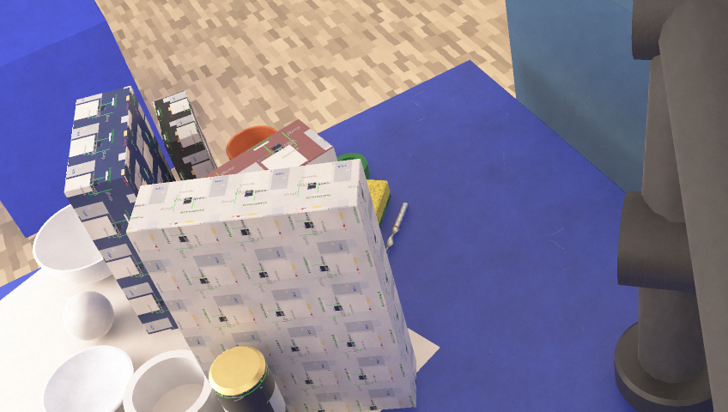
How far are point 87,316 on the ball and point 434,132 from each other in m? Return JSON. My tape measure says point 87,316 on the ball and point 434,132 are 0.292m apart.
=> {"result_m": 0.292}
